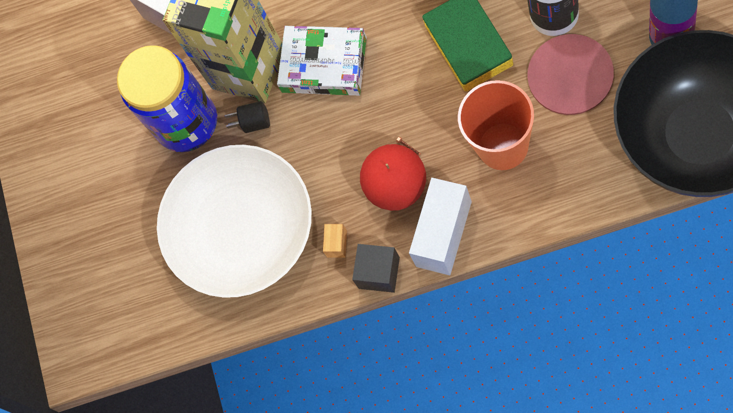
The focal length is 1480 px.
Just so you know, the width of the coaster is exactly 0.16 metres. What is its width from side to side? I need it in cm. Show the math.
Actual span = 16.0 cm, as given
No estimate is needed, so the answer is 16.0 cm.
